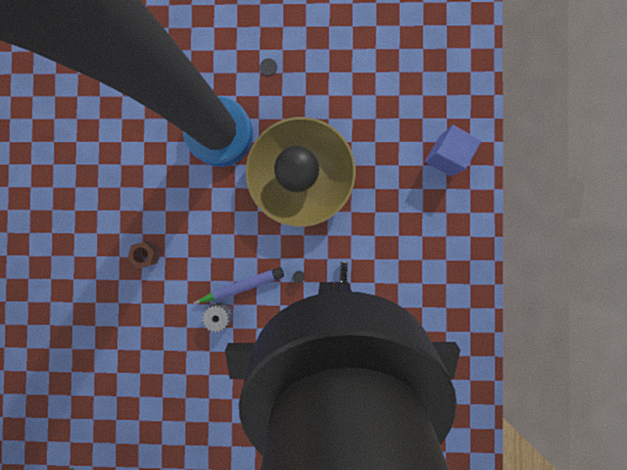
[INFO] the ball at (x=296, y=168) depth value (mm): 324
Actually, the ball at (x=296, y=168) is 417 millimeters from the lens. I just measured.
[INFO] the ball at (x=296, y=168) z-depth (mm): 417
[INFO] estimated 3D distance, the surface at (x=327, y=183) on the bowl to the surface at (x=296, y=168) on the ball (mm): 88
